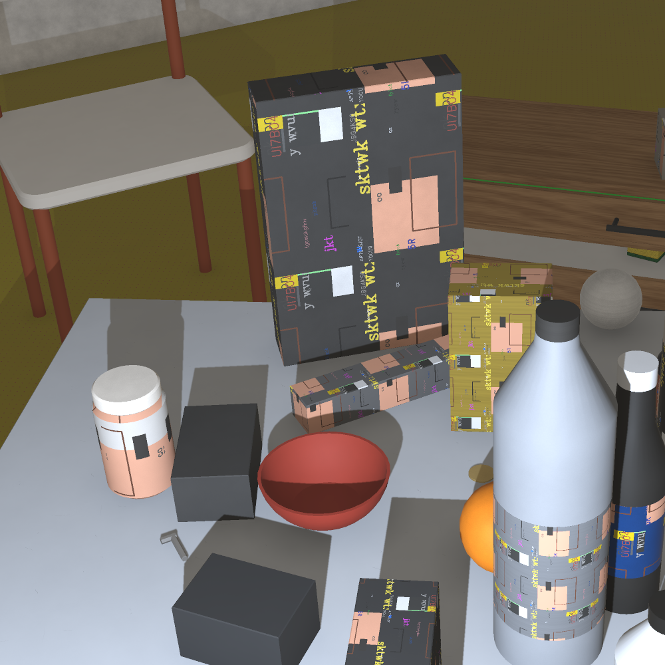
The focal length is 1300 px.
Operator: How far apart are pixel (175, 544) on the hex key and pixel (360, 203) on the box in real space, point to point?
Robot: About 394 mm
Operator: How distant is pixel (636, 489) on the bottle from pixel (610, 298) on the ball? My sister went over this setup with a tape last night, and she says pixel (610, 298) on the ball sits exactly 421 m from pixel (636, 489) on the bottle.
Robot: About 421 mm, going by the photo. Is 421 m a typo?
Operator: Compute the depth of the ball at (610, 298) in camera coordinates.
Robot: About 1382 mm
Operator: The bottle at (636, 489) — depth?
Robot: About 995 mm
